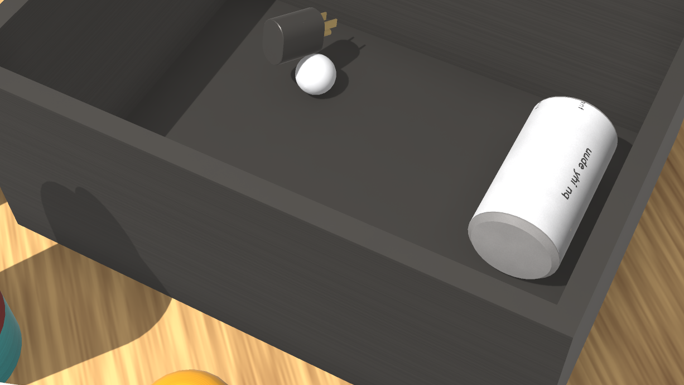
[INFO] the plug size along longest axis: 6 cm
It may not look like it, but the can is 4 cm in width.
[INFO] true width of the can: 4 cm
